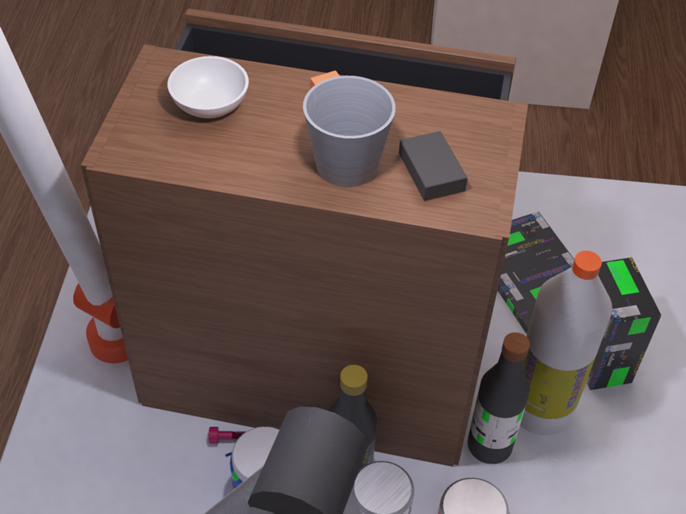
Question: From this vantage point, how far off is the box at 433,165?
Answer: 102.7 cm

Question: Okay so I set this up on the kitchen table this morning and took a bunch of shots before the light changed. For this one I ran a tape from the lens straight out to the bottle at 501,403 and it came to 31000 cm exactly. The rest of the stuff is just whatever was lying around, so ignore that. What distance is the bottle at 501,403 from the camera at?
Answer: That 31000 cm doesn't fit this picture. I'd estimate 123.6 cm.

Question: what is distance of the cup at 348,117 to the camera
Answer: 104.8 cm

